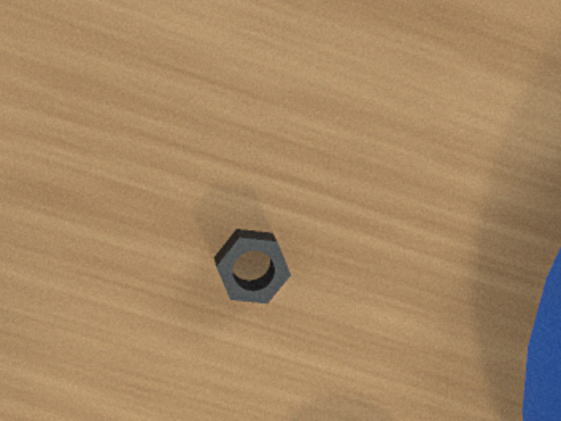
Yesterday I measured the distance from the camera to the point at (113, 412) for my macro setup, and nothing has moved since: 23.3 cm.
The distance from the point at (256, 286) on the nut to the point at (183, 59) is 6 cm.
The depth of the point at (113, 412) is 23.3 cm.
